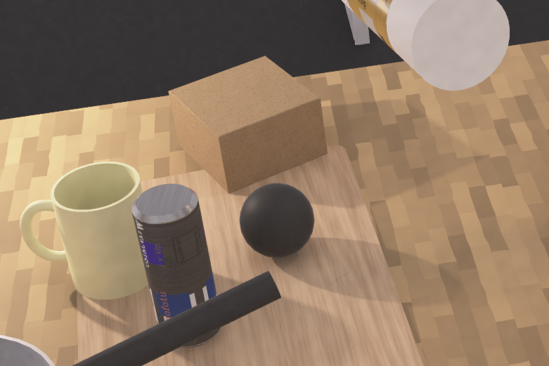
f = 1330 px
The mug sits 113cm from the camera.
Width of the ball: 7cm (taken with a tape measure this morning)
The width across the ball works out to 7cm.
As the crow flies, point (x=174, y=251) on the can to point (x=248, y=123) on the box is 27cm.
